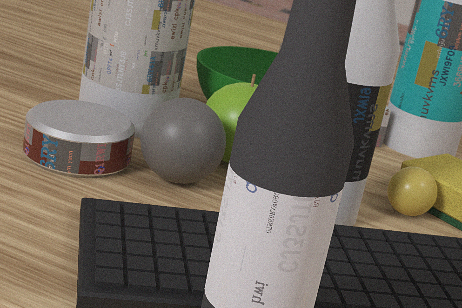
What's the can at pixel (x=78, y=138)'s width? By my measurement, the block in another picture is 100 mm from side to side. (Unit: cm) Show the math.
Depth ≈ 71.1 cm
Edge pixels: (24, 131), (132, 146)
Size in pixels = √((132 - 24)² + (146 - 131)²) = 109 px
Focal length ≈ 930 px
Physical size = depth × size in pixels / focal length = 71.1 × 109 / 930 = 8.3 cm
